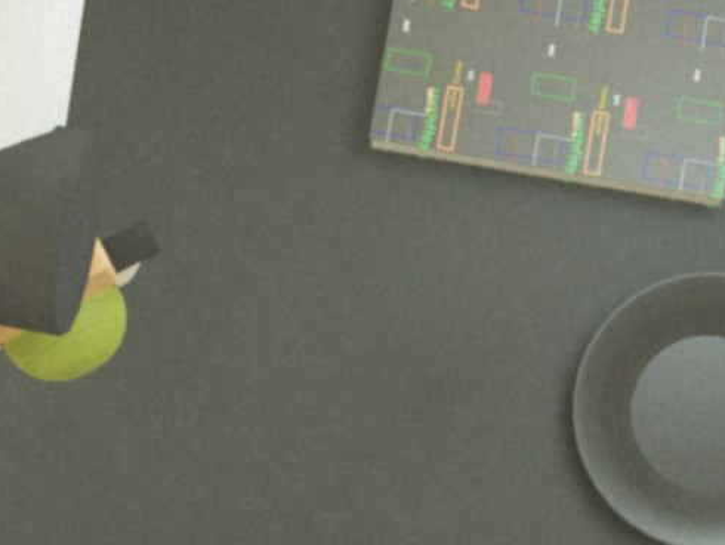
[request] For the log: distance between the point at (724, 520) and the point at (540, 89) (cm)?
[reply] about 30.3 cm
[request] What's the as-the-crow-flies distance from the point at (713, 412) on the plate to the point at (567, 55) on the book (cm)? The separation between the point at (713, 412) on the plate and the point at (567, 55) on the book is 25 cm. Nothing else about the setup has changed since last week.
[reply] 25 cm
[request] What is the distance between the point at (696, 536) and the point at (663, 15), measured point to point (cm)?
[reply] about 33.8 cm
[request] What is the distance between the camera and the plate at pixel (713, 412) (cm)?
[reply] about 136.4 cm
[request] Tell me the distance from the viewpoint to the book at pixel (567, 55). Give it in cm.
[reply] about 137.4 cm
